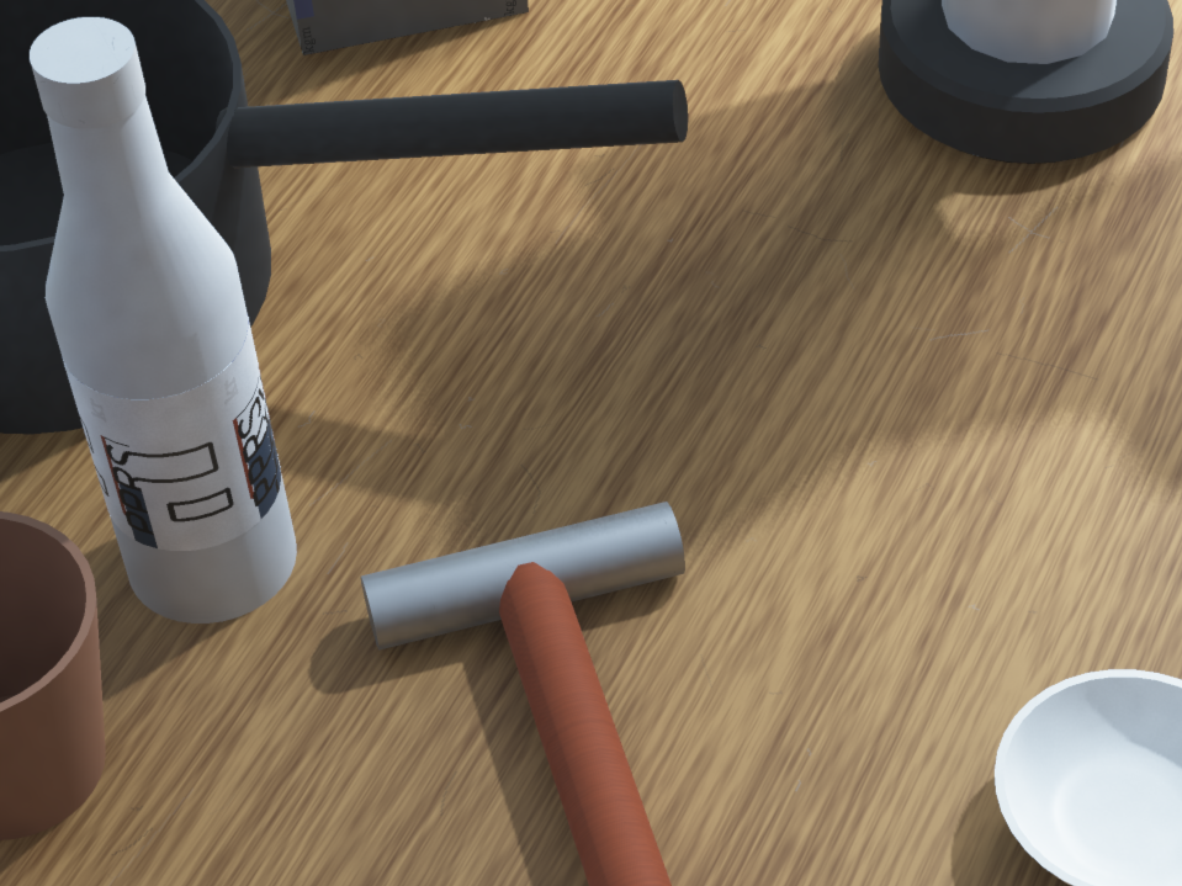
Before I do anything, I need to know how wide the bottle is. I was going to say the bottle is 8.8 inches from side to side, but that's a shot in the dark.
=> About 2.3 inches across.
